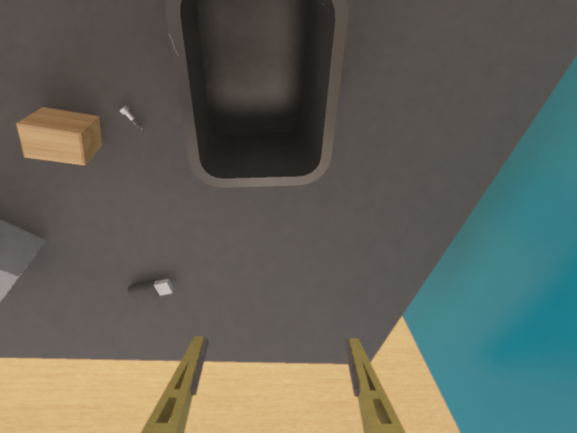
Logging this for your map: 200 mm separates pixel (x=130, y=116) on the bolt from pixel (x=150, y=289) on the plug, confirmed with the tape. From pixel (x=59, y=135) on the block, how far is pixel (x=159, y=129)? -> 74 mm
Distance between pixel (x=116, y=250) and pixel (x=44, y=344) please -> 202 mm
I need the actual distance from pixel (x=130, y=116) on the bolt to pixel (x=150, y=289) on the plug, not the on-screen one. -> 200 mm
